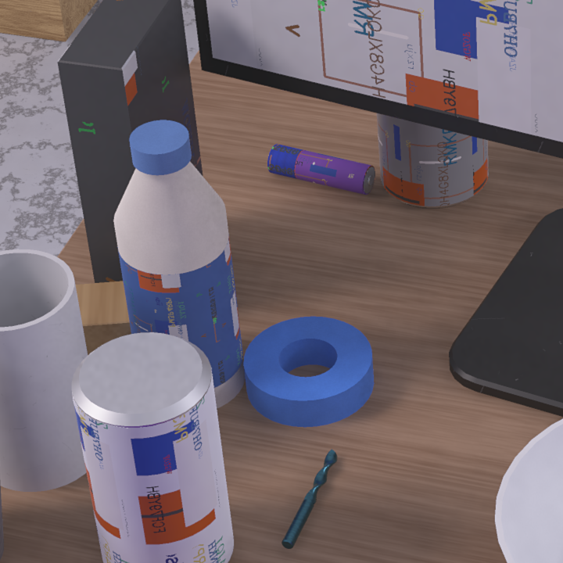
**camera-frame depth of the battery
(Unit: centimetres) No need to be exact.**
134 cm

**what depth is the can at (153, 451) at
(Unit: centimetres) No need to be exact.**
102 cm

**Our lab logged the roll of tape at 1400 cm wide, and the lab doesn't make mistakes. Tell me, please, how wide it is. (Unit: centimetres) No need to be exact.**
I think there's been a mix-up: it looks like 7 cm, not 1400 cm.

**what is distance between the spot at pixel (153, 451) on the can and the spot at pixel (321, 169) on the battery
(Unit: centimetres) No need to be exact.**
35 cm

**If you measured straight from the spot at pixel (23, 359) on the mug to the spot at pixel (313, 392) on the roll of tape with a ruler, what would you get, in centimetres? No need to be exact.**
16 cm

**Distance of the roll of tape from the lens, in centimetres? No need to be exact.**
117 cm

